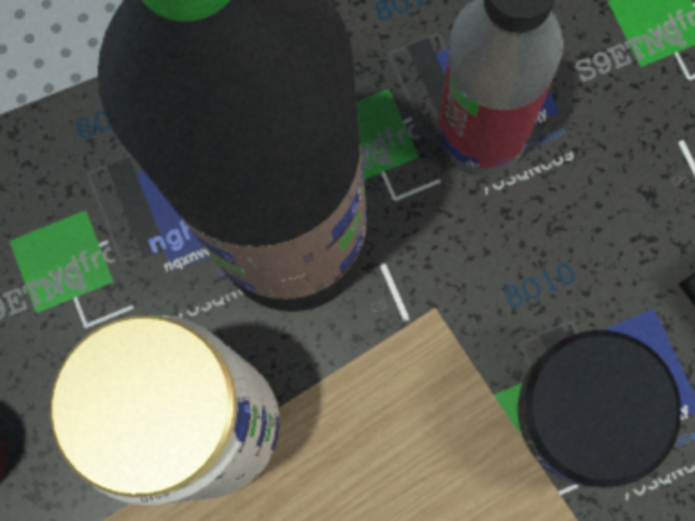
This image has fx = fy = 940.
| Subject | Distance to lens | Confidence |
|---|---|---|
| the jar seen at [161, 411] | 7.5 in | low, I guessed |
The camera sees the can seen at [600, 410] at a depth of 19.3 in.
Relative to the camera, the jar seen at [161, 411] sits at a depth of 15.3 in.
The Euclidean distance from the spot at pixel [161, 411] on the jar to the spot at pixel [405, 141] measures 9.8 in.
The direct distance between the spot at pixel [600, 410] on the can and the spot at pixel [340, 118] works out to 9.9 in.
